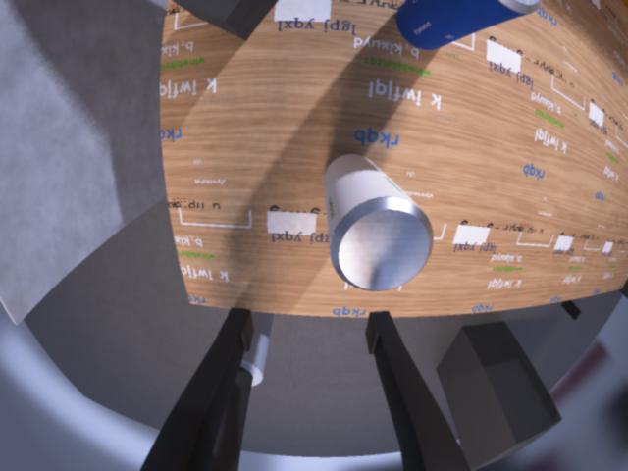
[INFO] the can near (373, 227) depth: 11.1 cm
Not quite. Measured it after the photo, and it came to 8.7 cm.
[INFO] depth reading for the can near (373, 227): 8.7 cm
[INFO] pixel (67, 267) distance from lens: 25.8 cm
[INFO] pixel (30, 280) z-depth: 18.3 cm
